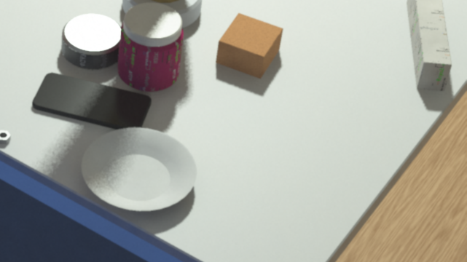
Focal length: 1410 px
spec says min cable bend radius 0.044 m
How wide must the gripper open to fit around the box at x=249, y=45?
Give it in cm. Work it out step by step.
Distance ≈ 192.2 cm
Endpoints: (222, 35), (275, 55)
Size in the image = √((275 - 222)² + (55 - 35)²) = 57 px
Physical size = distance · size in the image / focal length = 192.2 · 57 / 1410 = 7.8 cm
